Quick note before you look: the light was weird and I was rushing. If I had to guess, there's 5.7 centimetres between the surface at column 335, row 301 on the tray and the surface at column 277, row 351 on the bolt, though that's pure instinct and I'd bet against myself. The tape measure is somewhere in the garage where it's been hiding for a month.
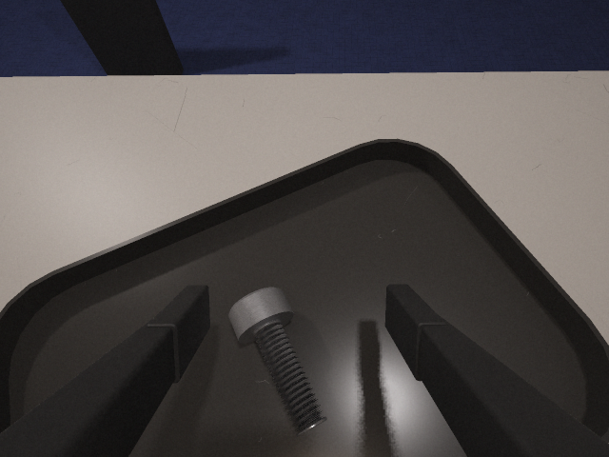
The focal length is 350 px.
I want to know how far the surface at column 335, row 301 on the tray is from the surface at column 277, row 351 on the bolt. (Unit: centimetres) 4.7 centimetres.
